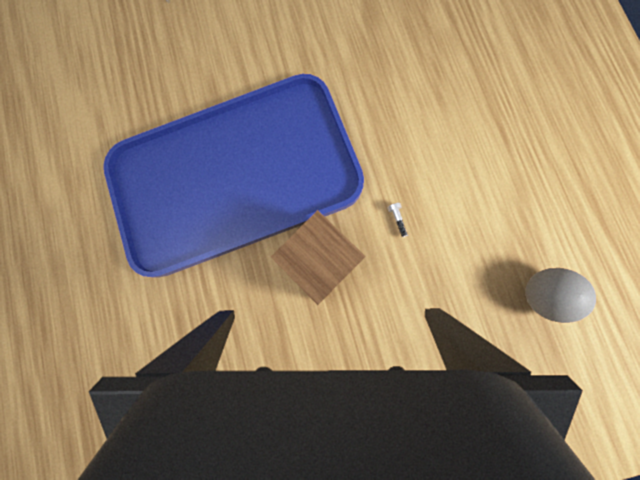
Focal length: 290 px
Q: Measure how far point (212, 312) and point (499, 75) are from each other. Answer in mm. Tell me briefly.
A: The vector from point (212, 312) to point (499, 75) has a length of 328 millimeters.
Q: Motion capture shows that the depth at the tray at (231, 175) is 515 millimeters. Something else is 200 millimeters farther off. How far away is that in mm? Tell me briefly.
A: That comes to 715 millimeters.
